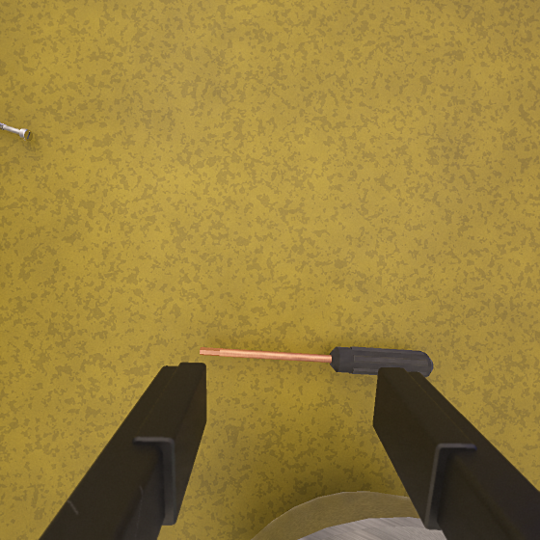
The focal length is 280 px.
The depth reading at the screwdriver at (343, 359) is 14 cm.
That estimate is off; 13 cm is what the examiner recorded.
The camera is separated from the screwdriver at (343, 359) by 13 cm.
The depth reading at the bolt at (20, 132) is 13 cm.
